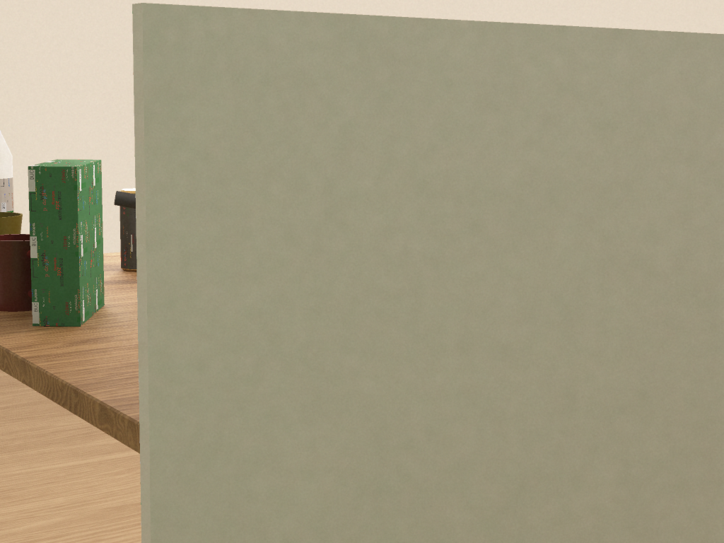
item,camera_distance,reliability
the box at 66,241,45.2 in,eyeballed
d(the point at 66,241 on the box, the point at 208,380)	20.1 in
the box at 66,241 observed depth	59.3 in
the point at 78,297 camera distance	59.7 in
